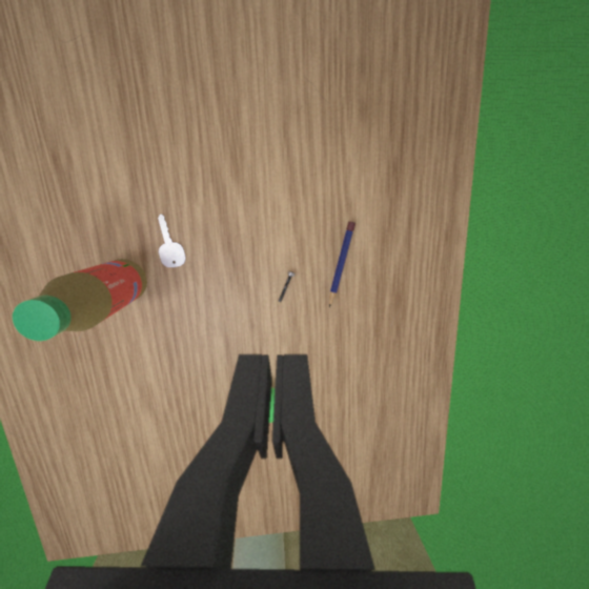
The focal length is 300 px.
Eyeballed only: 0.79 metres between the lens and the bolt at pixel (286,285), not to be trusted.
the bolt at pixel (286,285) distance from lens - 0.352 metres
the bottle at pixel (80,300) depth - 0.234 metres
